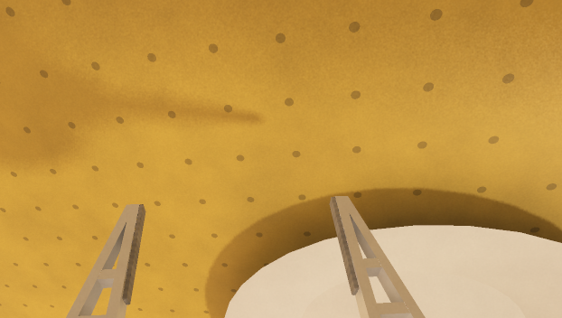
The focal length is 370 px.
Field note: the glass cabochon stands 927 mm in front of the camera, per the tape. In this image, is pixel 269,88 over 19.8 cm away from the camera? no
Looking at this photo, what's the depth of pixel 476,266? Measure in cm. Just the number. 18
